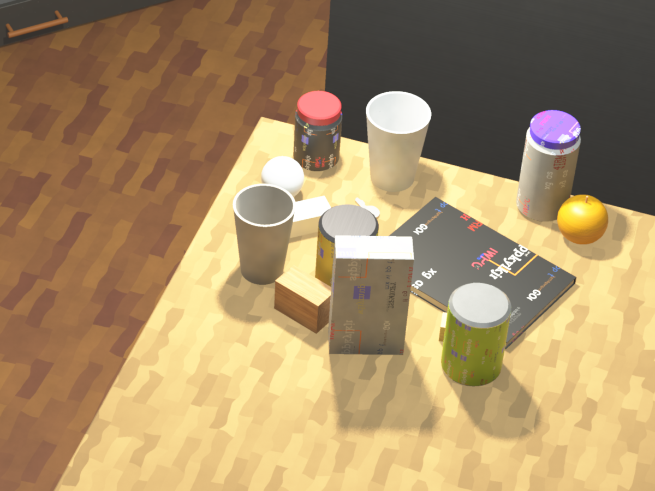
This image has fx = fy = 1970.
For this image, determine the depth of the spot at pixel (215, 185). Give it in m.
approx. 3.59 meters
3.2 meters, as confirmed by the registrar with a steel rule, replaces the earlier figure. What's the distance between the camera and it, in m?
3.2 meters
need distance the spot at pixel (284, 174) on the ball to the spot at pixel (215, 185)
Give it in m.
approx. 0.94 meters
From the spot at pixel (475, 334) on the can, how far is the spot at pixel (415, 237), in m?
approx. 0.24 meters
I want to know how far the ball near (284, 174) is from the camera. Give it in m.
approx. 2.27 meters
